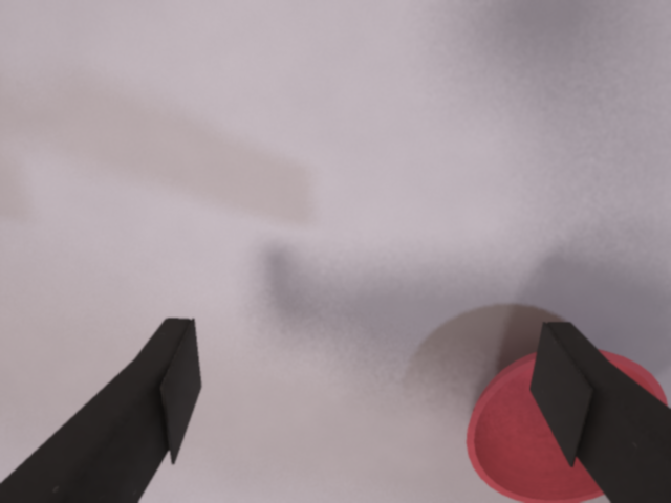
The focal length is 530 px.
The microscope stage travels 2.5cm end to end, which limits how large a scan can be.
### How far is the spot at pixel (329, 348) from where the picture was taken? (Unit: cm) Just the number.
21.7

